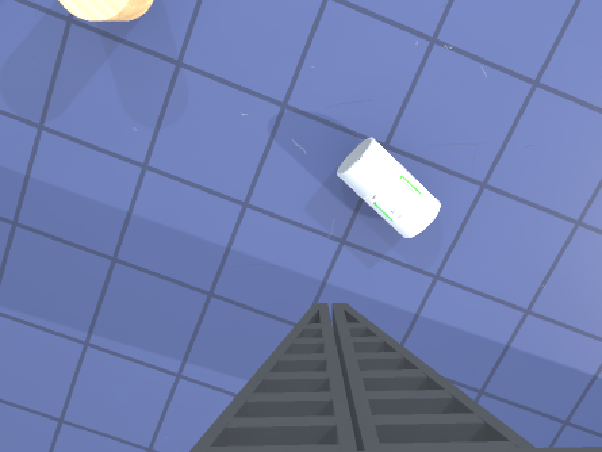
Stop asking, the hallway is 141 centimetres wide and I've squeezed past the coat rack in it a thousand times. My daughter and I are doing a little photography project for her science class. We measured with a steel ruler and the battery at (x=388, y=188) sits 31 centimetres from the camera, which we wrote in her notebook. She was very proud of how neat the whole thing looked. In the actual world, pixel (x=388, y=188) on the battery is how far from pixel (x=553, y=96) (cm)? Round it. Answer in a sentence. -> I get 10 centimetres.
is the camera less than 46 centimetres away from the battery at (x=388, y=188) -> Yes.
